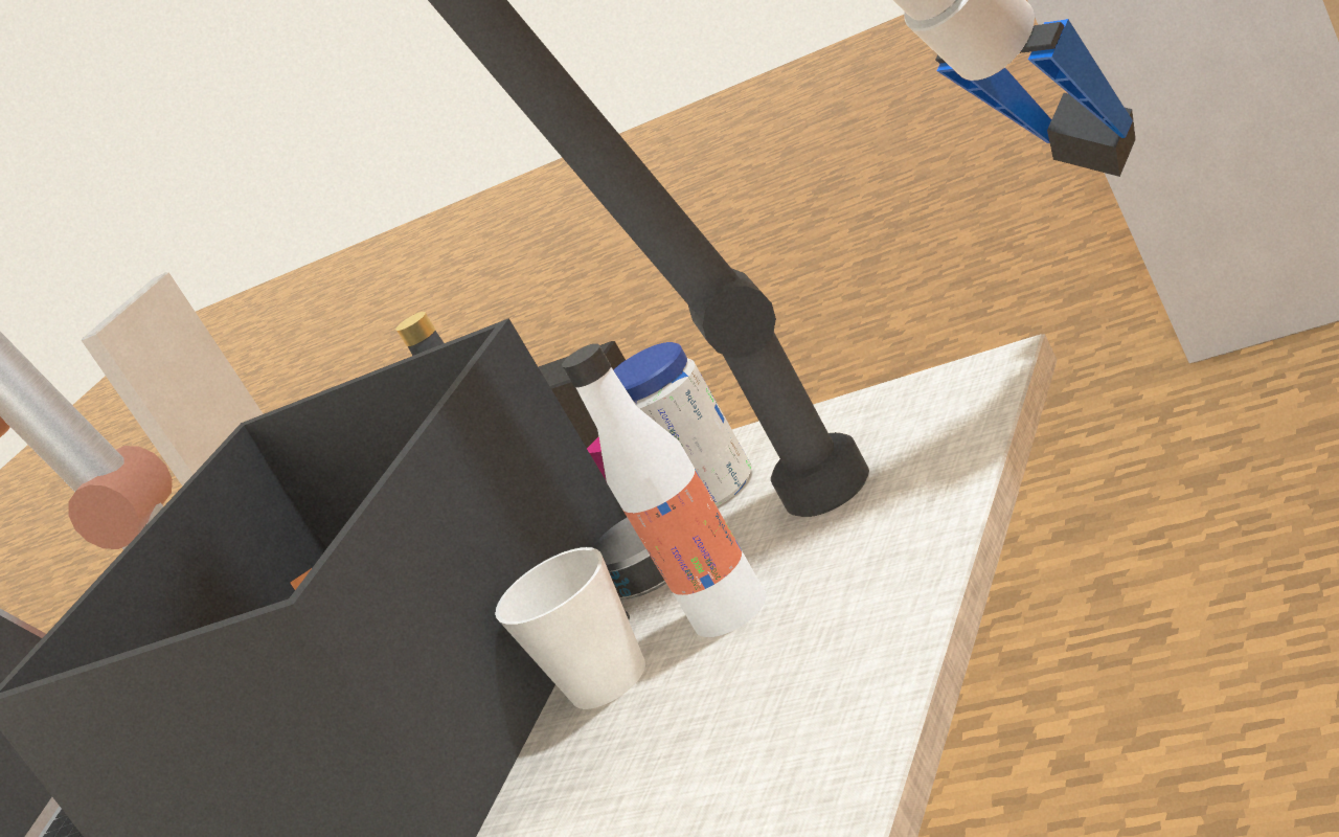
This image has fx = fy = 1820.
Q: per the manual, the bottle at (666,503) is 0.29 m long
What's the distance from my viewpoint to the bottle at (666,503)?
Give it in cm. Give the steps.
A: True size ≈ 29.0 cm (your figure)
Endpoints: (577, 349), (738, 626)
Size in pixels = √((738 − 577)² + (626 − 349)²) = 320 px
Distance = focal length × true size ÷ size in pixels = 1820 × 29.0 ÷ 320 = 164.9 cm
